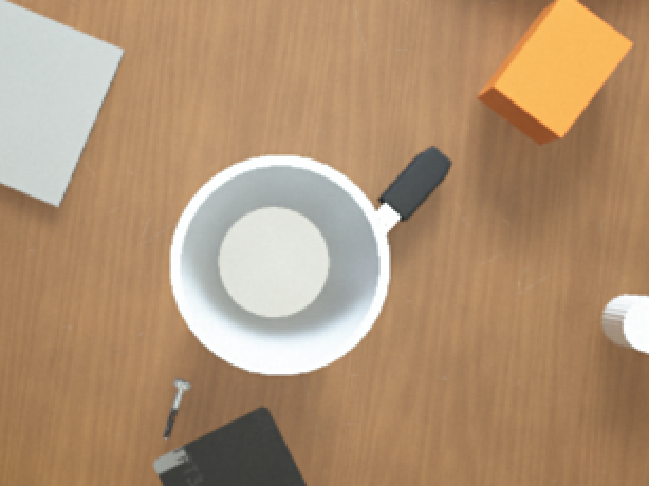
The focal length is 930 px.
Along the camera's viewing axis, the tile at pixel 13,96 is 379 mm out.
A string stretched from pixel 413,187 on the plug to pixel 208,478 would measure 148 mm.
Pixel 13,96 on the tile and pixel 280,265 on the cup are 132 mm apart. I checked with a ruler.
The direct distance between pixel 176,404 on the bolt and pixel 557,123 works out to 190 mm.
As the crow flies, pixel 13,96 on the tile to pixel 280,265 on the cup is 132 mm.
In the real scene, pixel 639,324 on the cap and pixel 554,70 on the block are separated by 106 mm, point to point.
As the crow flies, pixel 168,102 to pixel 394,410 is 161 mm.
